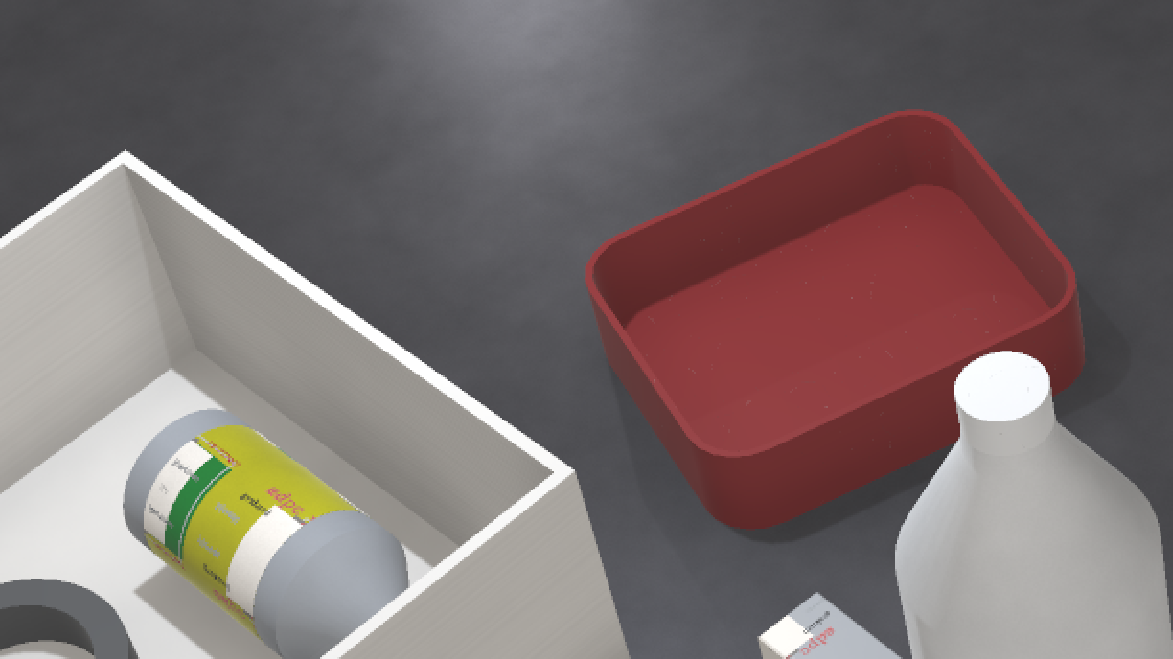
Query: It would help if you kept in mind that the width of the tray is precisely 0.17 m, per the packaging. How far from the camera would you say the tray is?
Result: about 1.41 m
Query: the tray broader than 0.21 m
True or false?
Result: false
